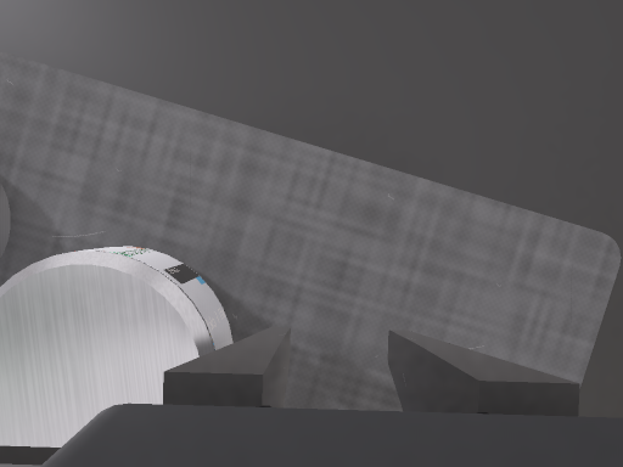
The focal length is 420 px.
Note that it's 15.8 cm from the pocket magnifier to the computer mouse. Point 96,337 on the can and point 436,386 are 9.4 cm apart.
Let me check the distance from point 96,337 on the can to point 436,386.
9.4 cm
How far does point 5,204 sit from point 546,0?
Approx. 20.6 cm
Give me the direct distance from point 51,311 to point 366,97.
Approx. 12.2 cm
